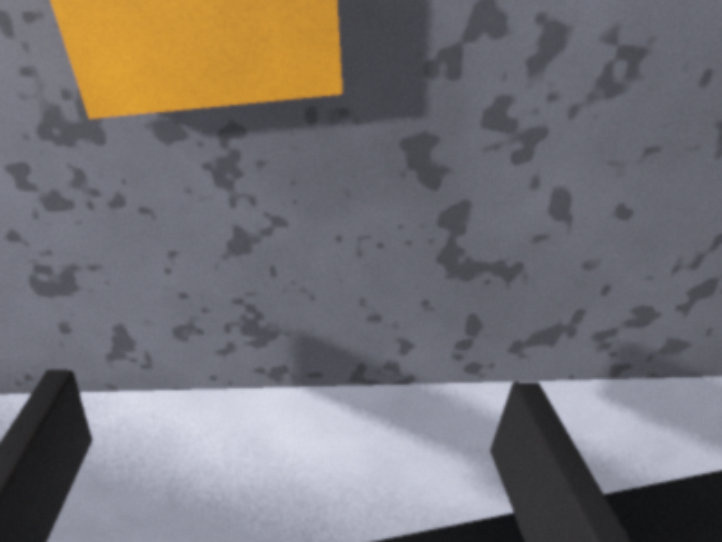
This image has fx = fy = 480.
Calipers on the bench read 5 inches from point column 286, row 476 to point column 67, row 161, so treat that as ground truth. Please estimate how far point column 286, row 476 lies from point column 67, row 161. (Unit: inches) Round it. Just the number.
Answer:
5
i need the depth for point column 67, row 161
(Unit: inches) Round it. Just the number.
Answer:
4
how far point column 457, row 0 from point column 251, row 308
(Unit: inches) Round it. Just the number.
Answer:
3
